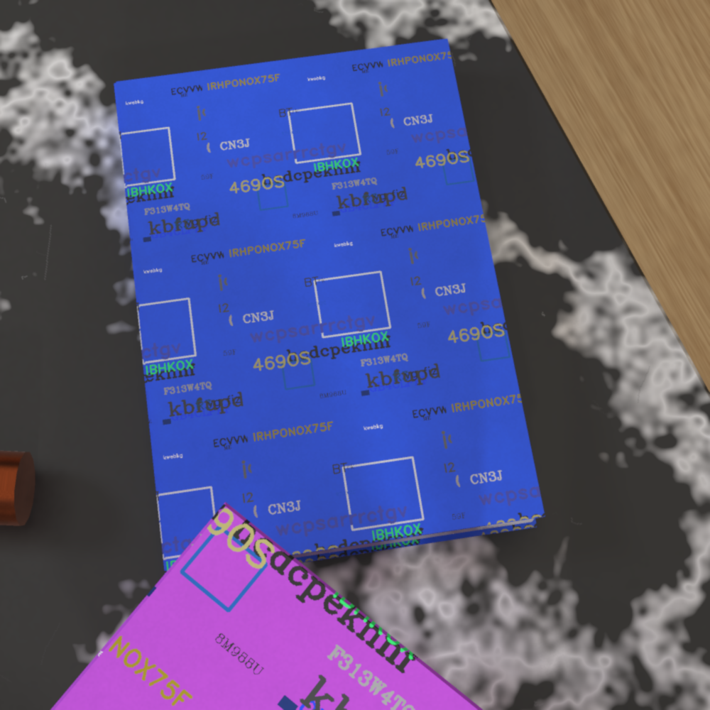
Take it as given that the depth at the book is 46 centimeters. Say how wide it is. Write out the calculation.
Distance from the camera = 46.0 cm, as given
Edge pixels: (140, 331), (497, 284)
Size in the image = √((497 - 140)² + (331 - 284)²) = 360 px
Focal length ≈ 1230 px
Physical size = distance from the camera · size in the image / focal length = 46.0 · 360 / 1230 = 13.5 cm
